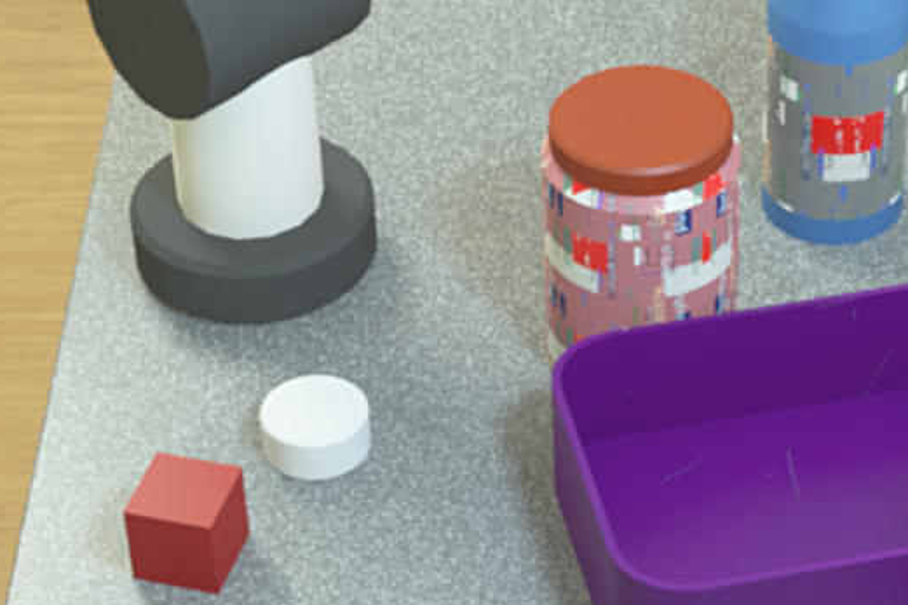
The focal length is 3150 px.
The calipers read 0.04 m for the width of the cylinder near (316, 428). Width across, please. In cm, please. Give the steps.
Actual size: about 4.0 cm (as stated)
Answer: 4.0 cm
